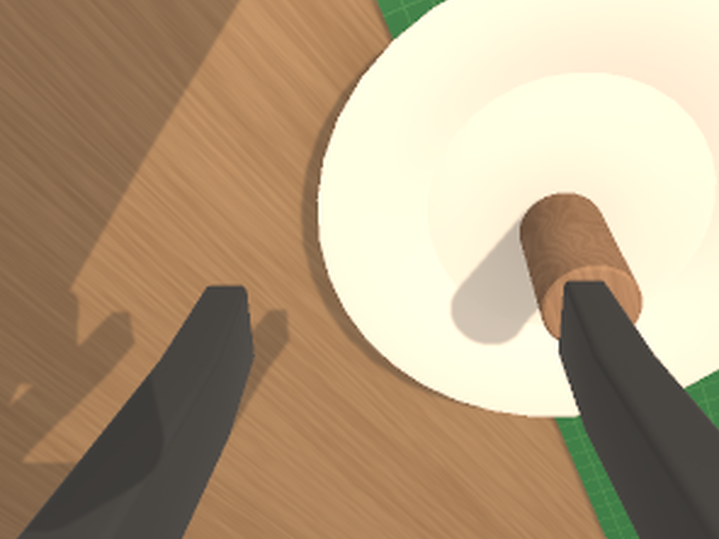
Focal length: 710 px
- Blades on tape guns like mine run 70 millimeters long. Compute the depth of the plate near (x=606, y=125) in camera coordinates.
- 281 millimeters
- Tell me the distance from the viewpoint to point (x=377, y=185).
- 295 millimeters
